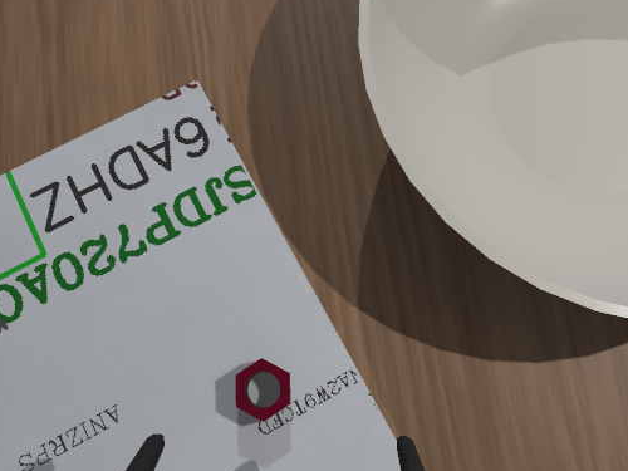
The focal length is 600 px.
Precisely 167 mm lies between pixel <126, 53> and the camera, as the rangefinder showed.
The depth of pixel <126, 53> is 167 mm.
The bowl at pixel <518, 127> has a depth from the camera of 157 mm.
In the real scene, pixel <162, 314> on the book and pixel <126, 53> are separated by 76 mm, point to point.
